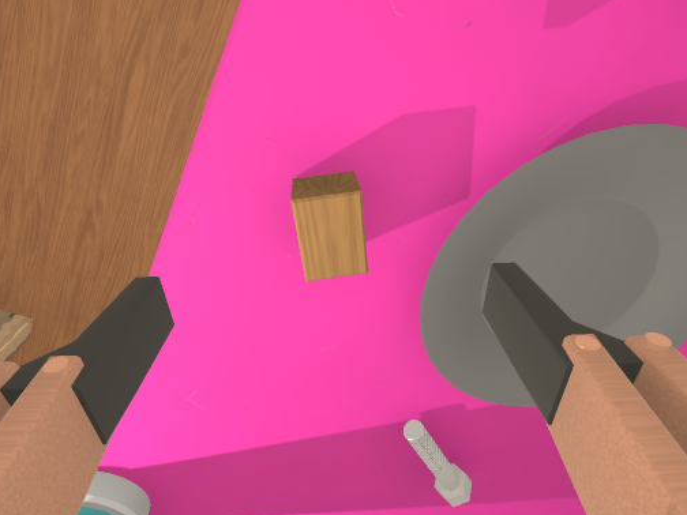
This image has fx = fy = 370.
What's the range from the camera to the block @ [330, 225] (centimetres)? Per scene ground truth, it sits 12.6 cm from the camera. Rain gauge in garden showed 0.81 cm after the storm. 12.6
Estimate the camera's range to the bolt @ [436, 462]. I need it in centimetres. 21.7
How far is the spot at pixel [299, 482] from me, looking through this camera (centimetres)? 24
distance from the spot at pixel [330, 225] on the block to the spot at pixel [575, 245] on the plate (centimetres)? 11.3
